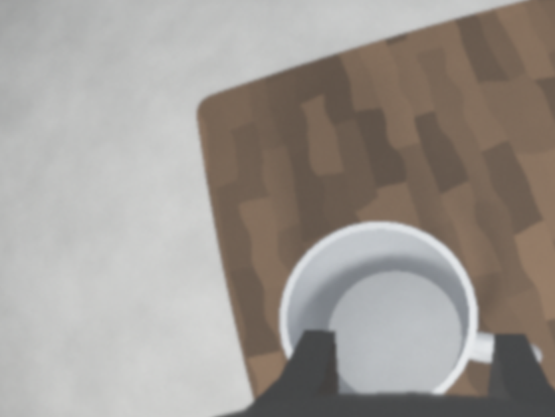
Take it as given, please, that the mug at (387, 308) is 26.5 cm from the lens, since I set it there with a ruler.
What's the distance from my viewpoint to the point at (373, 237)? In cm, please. 21
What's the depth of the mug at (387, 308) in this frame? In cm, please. 26.5
